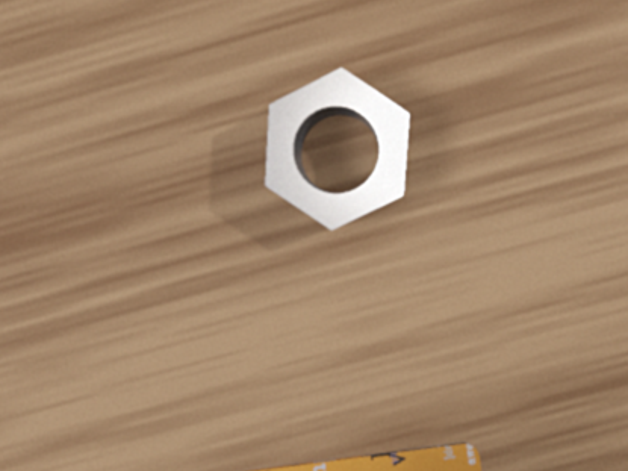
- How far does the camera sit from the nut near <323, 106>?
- 11.5 cm
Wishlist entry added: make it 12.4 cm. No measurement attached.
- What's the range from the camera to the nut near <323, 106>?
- 11.5 cm
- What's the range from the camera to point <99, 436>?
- 13.7 cm
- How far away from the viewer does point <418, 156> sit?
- 12.7 cm
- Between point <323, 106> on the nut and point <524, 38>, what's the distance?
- 4.5 cm
